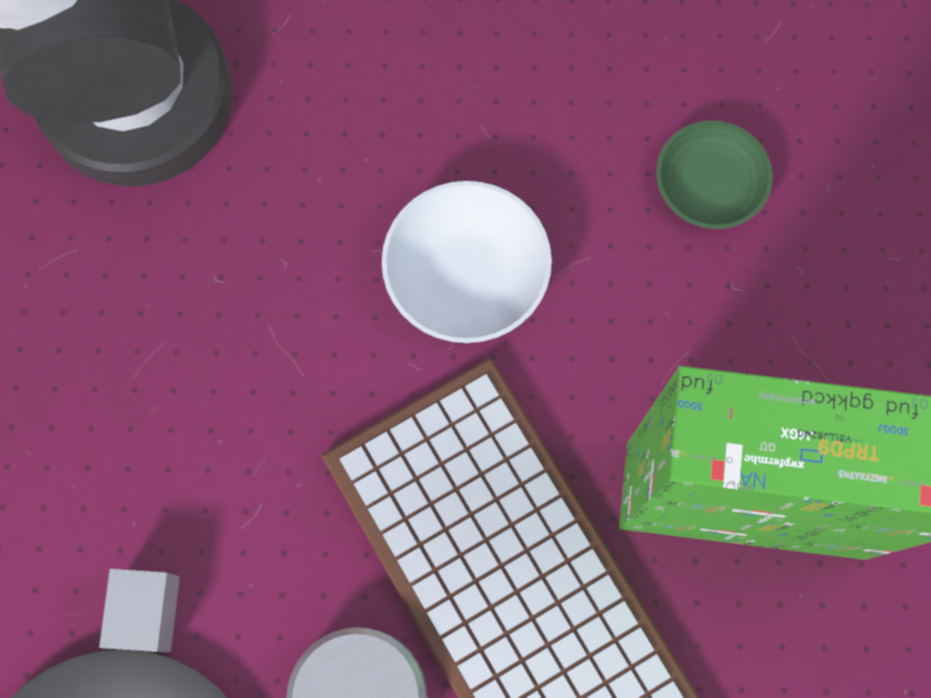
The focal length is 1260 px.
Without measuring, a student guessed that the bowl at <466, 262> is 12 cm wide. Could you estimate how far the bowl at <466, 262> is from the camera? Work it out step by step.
True size ≈ 11.2 cm
Opposite edges: (408, 320), (525, 203)
Size in the image = √((525 - 408)² + (320 - 203)²) = 165 px
Depth = focal length · true size / size in the image = 1260 · 11.2 / 165 = 85.5 cm
